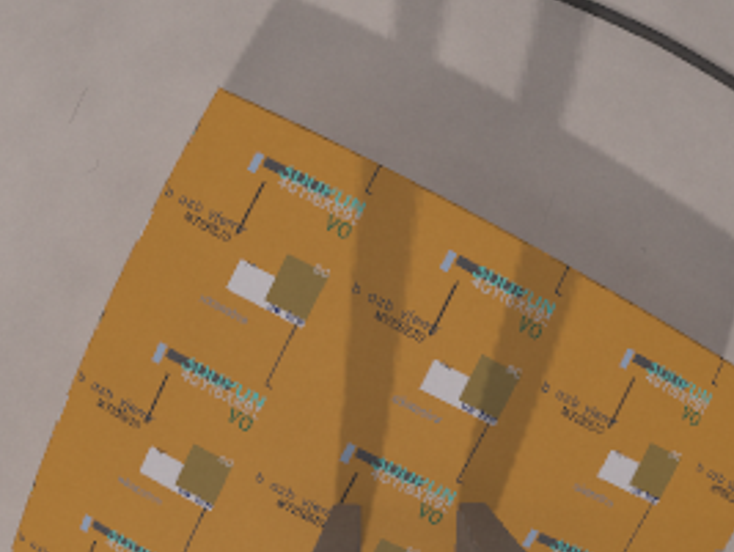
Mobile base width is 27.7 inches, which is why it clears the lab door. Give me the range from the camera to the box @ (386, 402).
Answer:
5.5 inches.
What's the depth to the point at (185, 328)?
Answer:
5.5 inches.
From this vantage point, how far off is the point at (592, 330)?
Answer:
5.5 inches.
